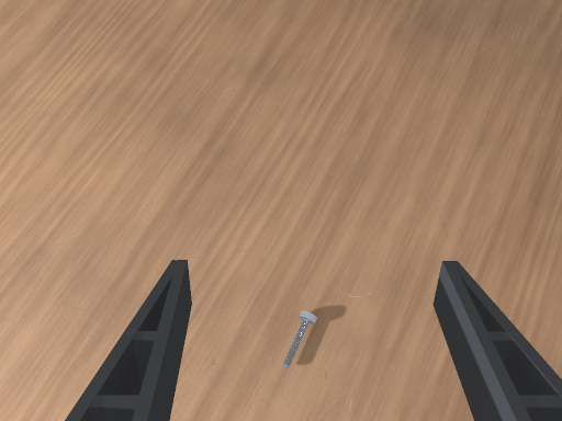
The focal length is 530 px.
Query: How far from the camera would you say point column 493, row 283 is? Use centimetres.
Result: 22.7 cm
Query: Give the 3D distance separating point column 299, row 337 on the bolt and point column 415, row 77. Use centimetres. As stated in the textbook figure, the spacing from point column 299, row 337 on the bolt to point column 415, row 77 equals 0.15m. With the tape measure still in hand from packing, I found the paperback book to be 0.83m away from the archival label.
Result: 15 cm
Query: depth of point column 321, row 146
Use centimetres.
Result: 26.1 cm
